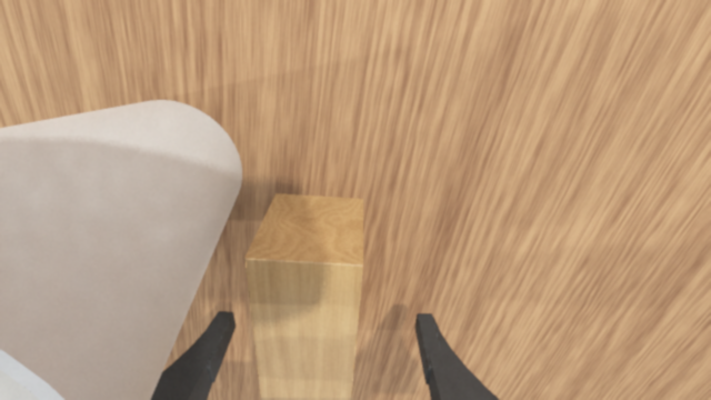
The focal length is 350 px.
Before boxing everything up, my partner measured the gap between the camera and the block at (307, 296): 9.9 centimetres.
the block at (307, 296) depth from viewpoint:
9.9 centimetres
